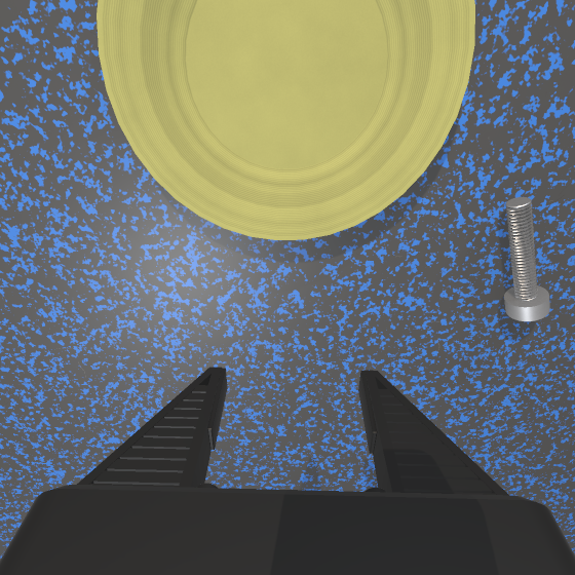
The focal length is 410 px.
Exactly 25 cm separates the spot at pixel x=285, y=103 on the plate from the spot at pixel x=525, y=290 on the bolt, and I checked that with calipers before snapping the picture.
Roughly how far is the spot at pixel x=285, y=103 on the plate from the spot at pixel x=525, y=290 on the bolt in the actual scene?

No need to estimate: it's 25 cm.

